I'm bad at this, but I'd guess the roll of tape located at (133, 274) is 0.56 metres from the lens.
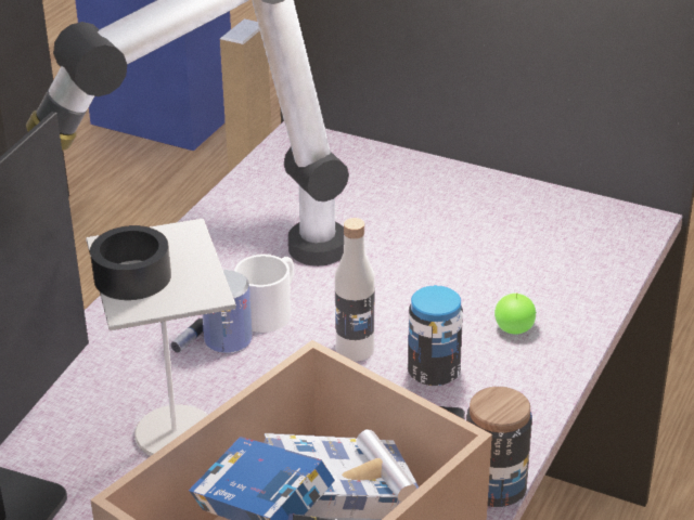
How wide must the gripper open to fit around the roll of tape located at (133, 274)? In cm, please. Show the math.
Depth ≈ 188.9 cm
Edges: (92, 266), (169, 259)
Size in pixels = √((169 − 92)² + (266 − 259)²) = 77 px
Focal length ≈ 1480 px
Physical size = depth × size in pixels / focal length = 188.9 × 77 / 1480 = 9.8 cm
